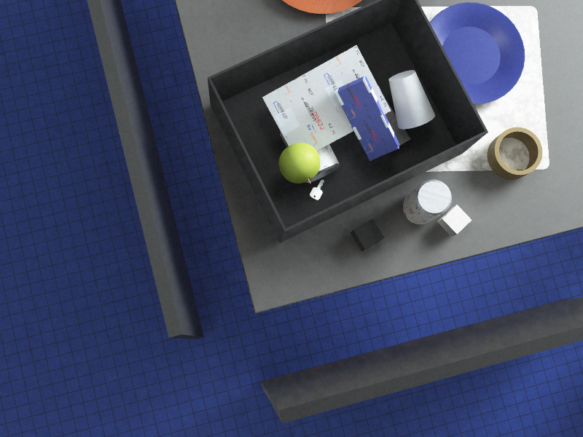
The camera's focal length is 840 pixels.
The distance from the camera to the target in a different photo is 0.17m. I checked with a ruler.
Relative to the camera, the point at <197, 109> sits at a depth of 2.2m.
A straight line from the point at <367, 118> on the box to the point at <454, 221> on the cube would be 0.3m long.
